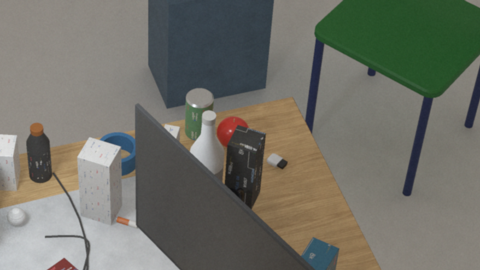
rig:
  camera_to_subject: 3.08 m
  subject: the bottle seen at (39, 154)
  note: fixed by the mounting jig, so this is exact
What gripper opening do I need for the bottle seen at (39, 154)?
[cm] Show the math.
Distance = 308.0 cm (given)
Opposite edges: (27, 153), (49, 152)
Size in pixels = √((49 - 27)² + (153 - 152)²) = 22 px
Focal length ≈ 1340 px
True size = distance × size in pixels / focal length = 308.0 × 22 / 1340 = 5.1 cm
